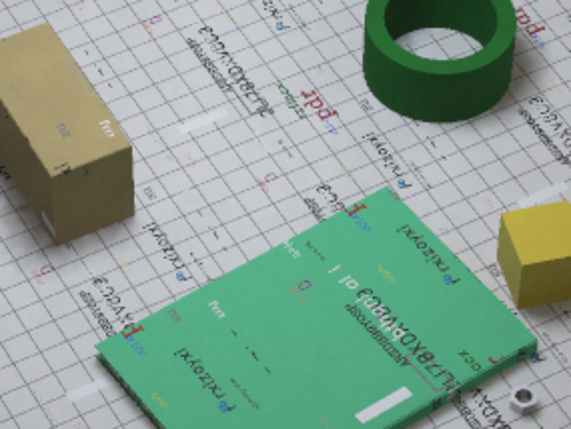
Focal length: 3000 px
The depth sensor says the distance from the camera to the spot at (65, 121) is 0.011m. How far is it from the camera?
I think there's been a mix-up: it looks like 1.91m, not 0.011m.
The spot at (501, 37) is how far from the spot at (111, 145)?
Around 0.28m
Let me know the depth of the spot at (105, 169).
Around 1.9m
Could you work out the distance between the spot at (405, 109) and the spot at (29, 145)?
Around 0.27m
